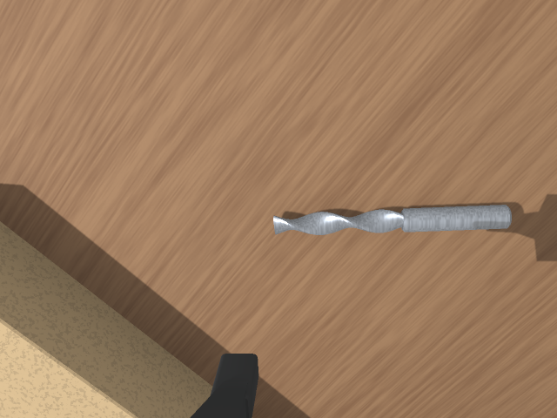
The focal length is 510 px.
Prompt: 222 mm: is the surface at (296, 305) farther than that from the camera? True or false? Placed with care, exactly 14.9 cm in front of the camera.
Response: false

